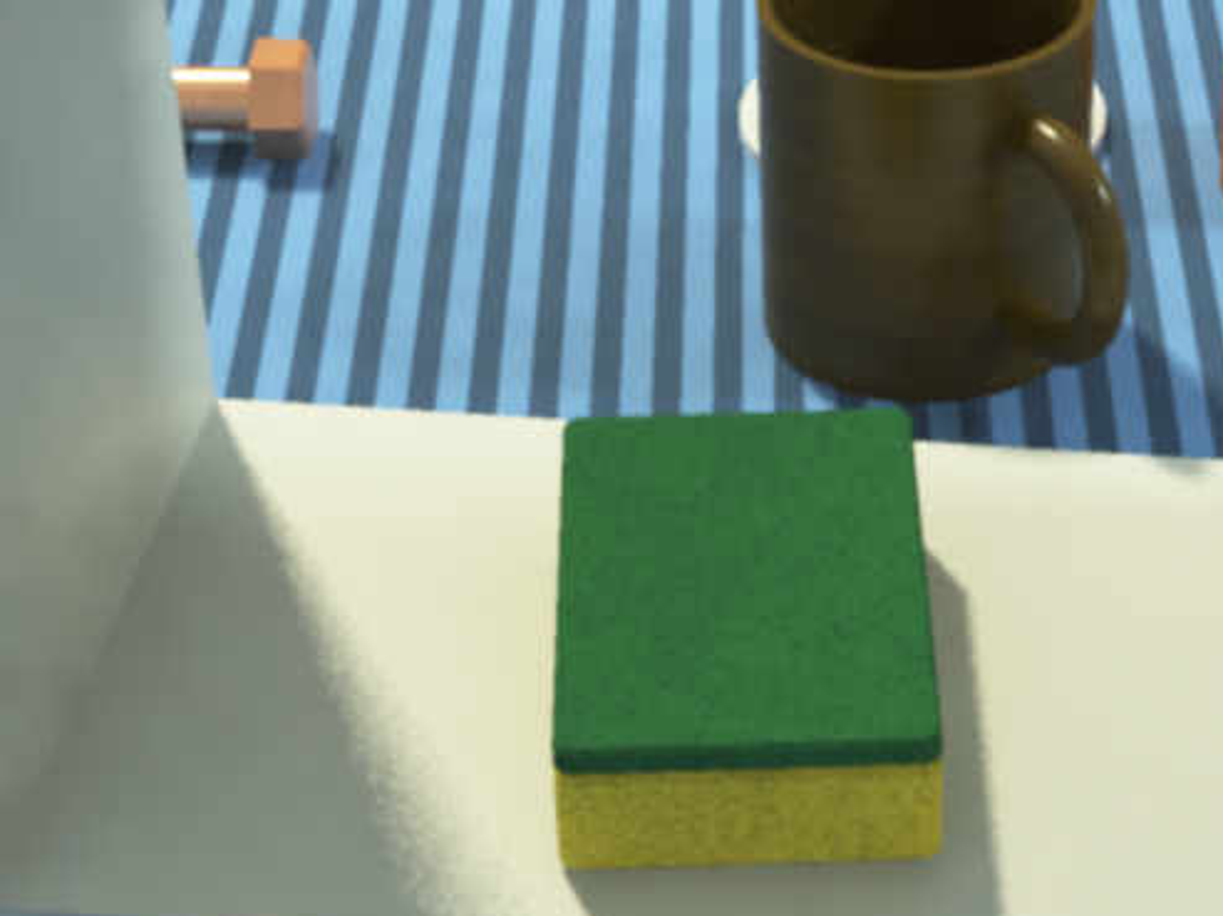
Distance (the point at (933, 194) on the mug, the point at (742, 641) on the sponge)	15 centimeters
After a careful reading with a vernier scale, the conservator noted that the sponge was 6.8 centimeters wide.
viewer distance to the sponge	67.6 centimeters
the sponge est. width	6.8 centimeters
